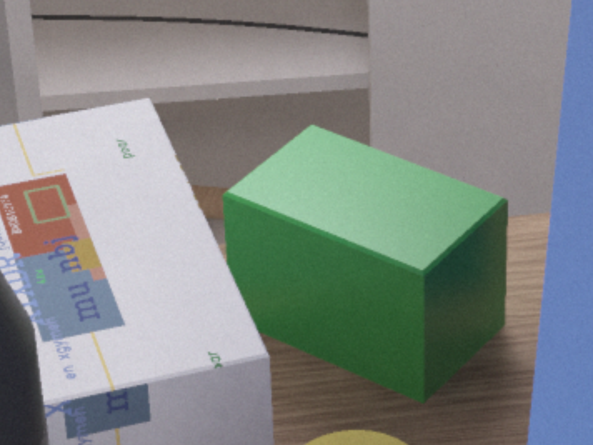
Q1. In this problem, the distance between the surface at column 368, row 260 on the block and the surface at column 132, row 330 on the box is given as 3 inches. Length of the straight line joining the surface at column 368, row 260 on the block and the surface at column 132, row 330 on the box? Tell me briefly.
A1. 3 inches

